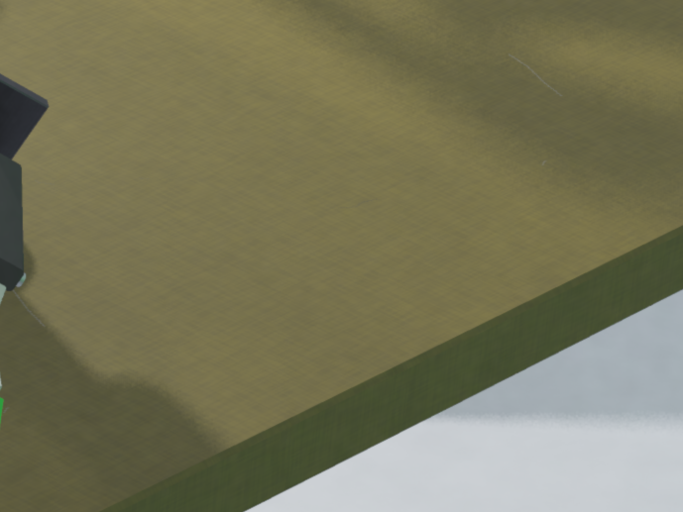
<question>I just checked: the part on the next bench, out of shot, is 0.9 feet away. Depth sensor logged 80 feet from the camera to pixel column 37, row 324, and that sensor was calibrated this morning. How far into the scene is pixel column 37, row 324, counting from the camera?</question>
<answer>That 80 feet doesn't fit this picture. I'd estimate 5.5 feet.</answer>
